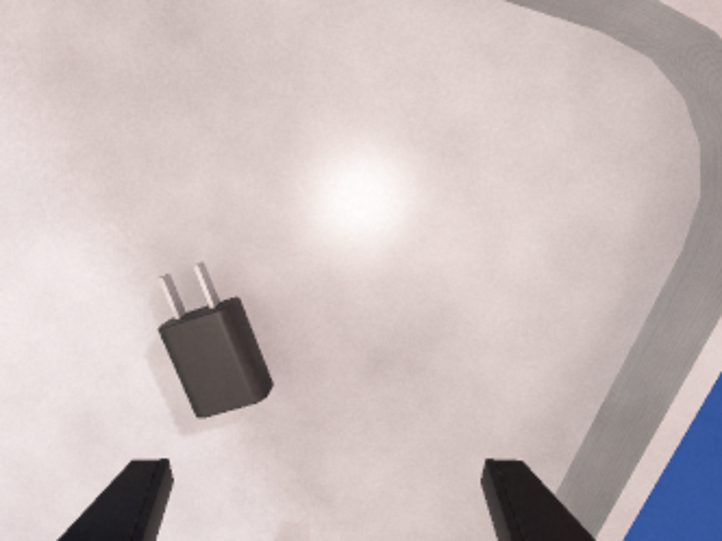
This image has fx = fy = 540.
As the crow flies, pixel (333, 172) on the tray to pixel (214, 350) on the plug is 0.07 m.
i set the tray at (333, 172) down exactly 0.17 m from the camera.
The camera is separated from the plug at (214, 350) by 0.16 m.
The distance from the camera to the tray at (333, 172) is 0.17 m.
